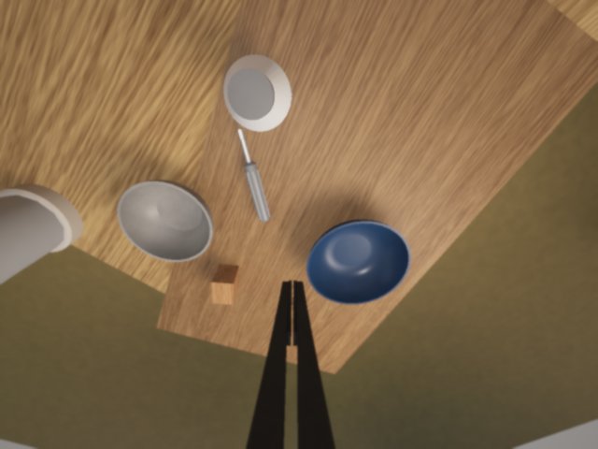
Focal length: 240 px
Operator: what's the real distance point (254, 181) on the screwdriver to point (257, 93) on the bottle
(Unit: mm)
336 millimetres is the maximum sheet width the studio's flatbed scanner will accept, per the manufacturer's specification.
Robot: 133
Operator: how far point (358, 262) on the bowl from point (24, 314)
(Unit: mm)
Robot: 2515
